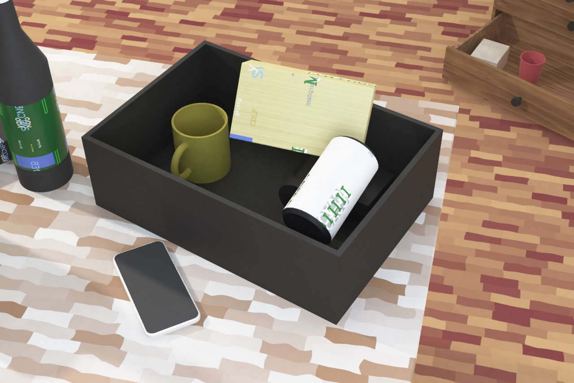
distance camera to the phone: 1.06 m
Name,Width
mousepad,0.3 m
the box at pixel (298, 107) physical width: 0.1 m
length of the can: 0.13 m
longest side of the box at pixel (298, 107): 0.17 m
